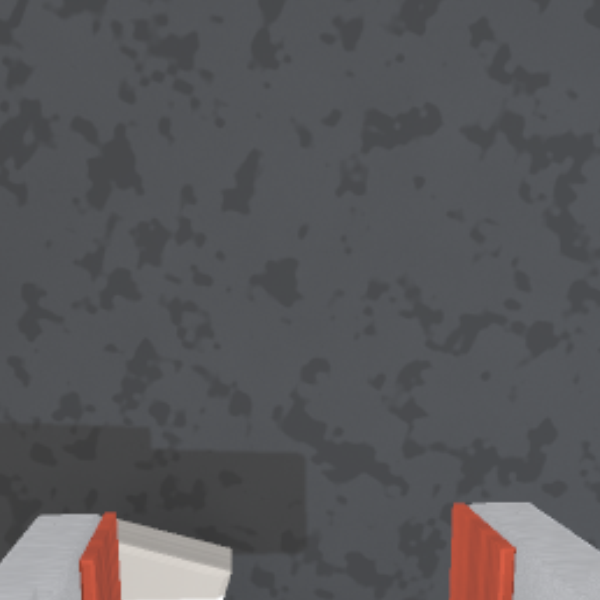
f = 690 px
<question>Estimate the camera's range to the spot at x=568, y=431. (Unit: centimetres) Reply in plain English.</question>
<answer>Roughly 15.7 centimeters.</answer>
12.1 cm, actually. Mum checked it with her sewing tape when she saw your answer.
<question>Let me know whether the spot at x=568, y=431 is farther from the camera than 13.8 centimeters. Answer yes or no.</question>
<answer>No</answer>
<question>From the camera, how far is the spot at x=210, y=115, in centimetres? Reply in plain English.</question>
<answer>11.4 centimeters from the camera.</answer>
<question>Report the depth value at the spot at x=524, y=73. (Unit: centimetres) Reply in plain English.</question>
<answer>It's 12 centimeters away.</answer>
